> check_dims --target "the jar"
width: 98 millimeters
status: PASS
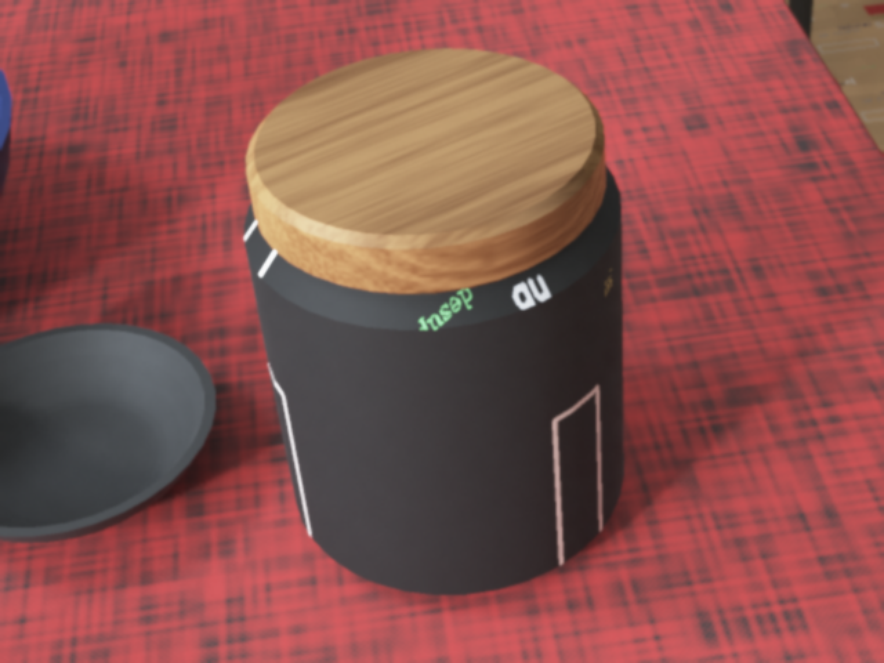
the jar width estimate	98 millimeters
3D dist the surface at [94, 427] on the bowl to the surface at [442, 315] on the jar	180 millimeters
